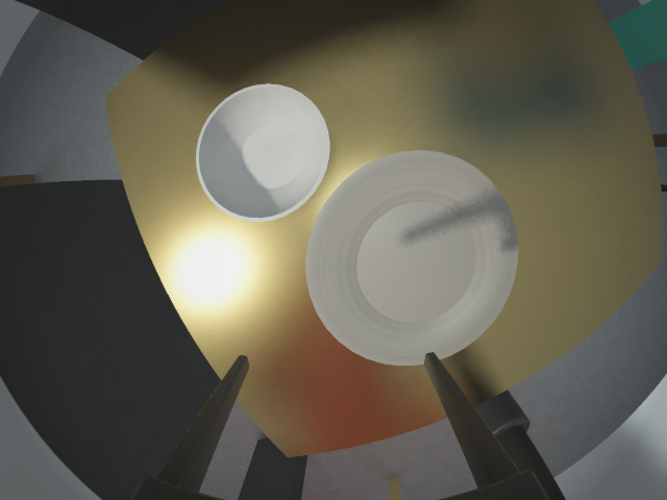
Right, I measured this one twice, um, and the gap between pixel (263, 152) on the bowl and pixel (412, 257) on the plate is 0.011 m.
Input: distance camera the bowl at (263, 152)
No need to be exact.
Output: 0.22 m
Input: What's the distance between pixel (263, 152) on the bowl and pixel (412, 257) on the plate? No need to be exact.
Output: It looks closer to 0.17 m, so I'd double-check that 0.011 m.
